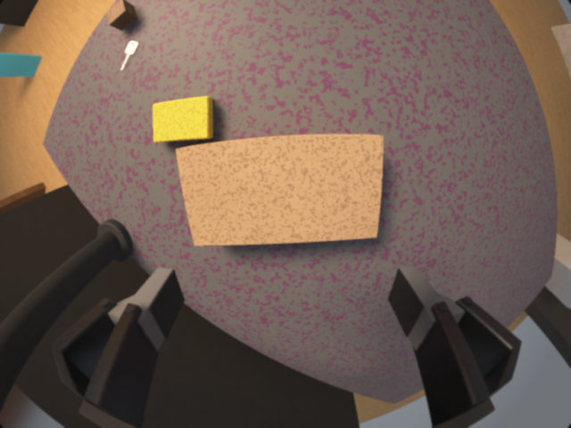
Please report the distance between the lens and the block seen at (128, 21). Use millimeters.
201 millimetres
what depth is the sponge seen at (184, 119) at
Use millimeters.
259 millimetres
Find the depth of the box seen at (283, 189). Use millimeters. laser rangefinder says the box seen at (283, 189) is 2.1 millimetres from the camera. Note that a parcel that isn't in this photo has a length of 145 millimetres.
It looks closer to 258 millimetres, so I'd double-check that 2.1 millimetres.
